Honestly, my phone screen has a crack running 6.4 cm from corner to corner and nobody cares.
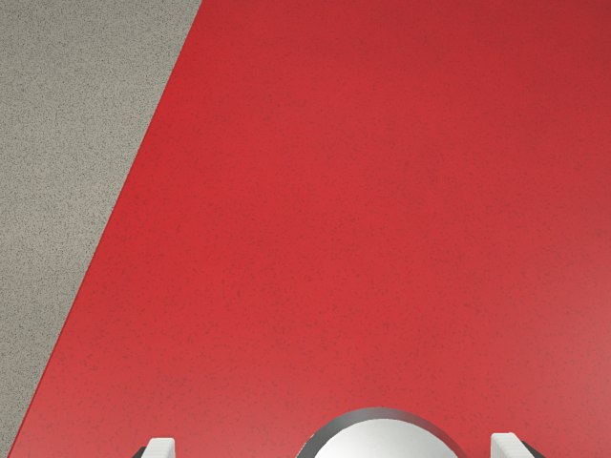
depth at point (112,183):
125.6 cm
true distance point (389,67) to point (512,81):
10.1 cm
